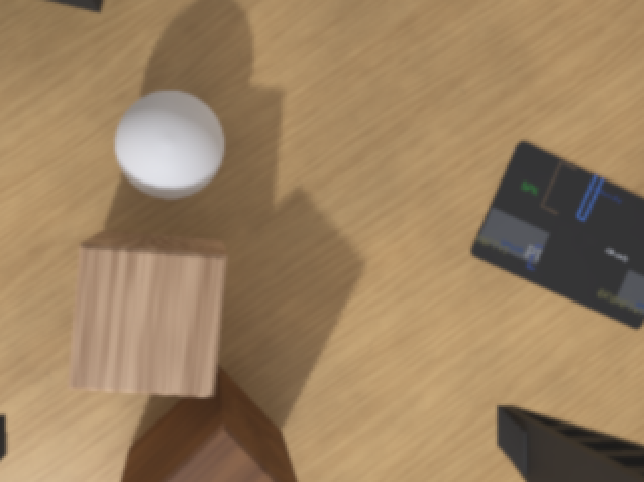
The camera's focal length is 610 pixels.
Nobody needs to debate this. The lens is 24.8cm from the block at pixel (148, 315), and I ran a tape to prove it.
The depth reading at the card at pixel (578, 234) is 34.8cm.
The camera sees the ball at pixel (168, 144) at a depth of 25.1cm.
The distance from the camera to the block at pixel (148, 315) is 24.8cm.
